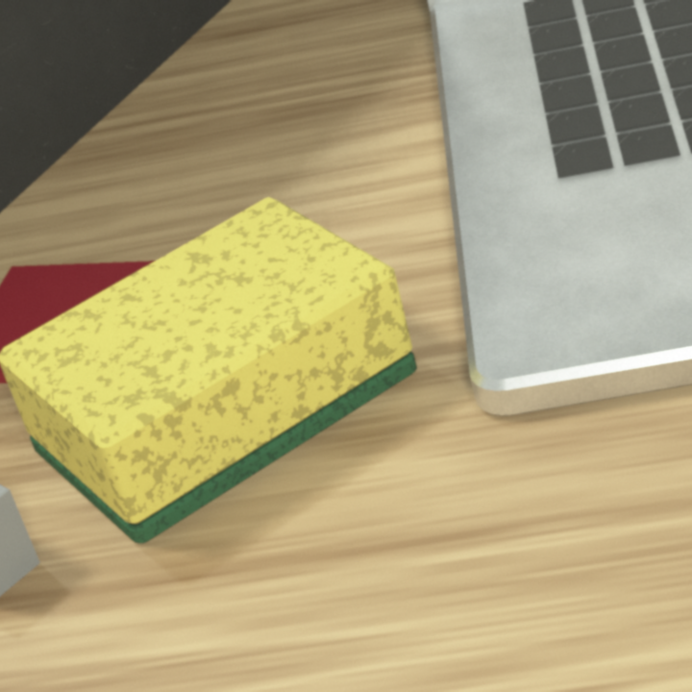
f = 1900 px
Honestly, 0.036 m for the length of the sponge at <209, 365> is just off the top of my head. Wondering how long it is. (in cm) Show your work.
Depth ~ 49.6 cm
Opposite edges: (46, 461), (387, 265)
Size in pixels = sqrt((387 - 46)**2 + (461 - 265)**2) = 393 px
Physical size = depth * size in pixels / focal length = 49.6 * 393 / 1900 = 10.3 cm
